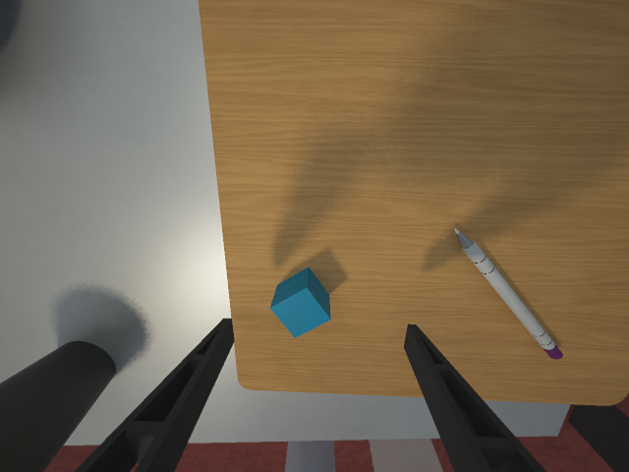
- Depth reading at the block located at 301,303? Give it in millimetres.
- about 146 millimetres
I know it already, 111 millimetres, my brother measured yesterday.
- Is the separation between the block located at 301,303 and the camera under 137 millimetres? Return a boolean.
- true
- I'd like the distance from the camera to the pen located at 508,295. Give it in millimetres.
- about 124 millimetres
